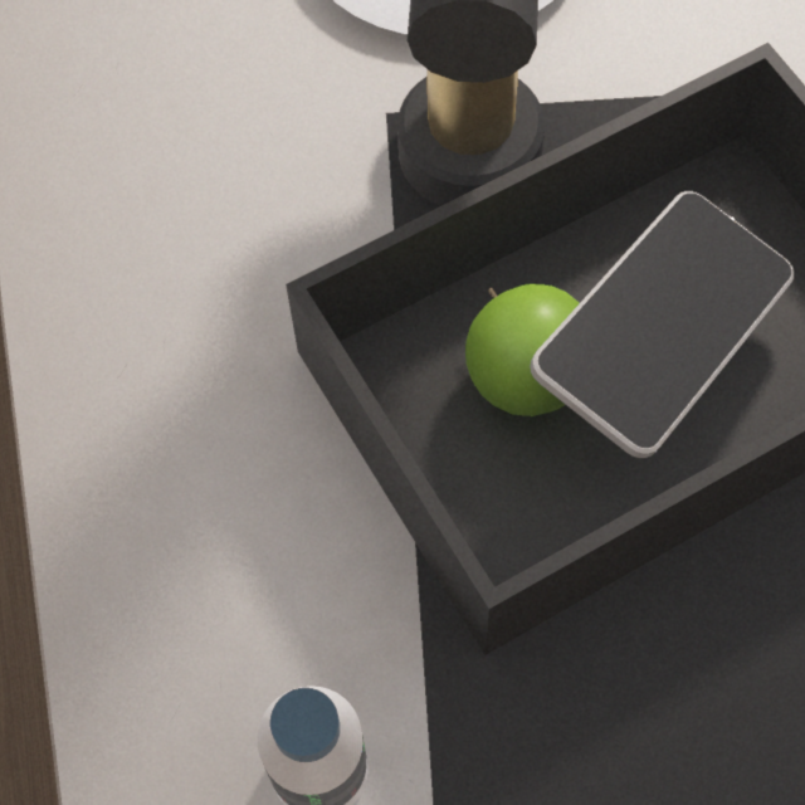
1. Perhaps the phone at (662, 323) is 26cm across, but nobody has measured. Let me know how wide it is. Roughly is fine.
8cm
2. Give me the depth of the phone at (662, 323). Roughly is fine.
80cm
